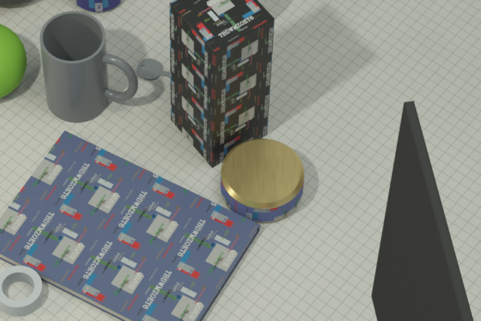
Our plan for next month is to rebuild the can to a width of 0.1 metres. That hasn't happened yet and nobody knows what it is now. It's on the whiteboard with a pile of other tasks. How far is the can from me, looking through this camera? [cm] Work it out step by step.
Real size ≈ 8.4 cm
Edges: (220, 180), (303, 180)
Apparent size = 303 - 220 = 83 px
Focal length ≈ 1870 px
Distance from the camera = focal length · real size / apparent size = 1870 · 8.4 / 83 = 189.3 cm
